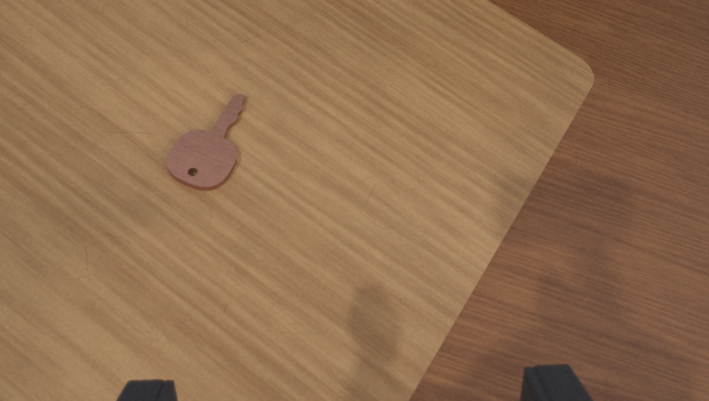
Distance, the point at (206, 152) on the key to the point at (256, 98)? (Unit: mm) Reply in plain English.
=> ~39 mm
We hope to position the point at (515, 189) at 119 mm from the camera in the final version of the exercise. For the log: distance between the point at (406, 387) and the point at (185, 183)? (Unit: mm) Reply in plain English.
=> Somewhere around 118 mm.
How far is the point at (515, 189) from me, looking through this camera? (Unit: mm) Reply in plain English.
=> Somewhere near 249 mm.
